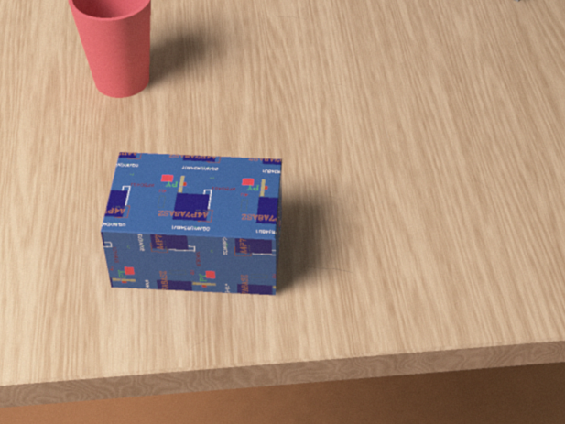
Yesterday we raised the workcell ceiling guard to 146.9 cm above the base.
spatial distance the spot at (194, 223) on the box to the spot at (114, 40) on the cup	20.3 cm
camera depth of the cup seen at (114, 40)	80.7 cm
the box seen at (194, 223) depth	68.2 cm
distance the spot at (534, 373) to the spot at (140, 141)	114.9 cm
